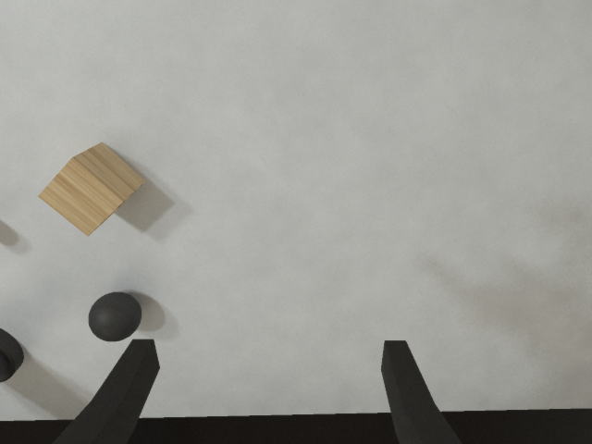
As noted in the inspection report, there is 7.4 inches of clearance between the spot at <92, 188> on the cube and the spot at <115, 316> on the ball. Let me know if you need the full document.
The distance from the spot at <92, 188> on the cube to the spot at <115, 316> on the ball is 7.4 inches.
